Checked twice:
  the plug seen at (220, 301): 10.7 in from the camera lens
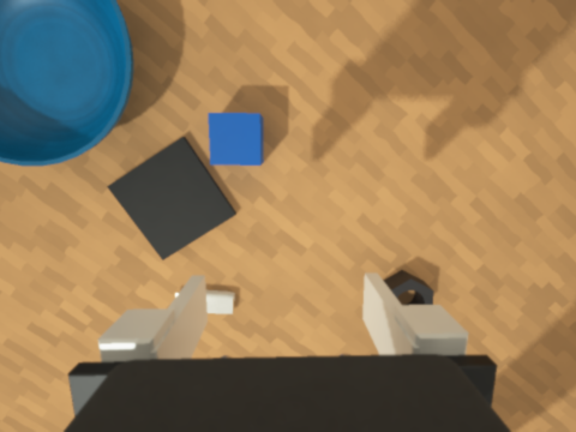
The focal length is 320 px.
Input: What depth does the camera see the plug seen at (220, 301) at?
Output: 10.7 in
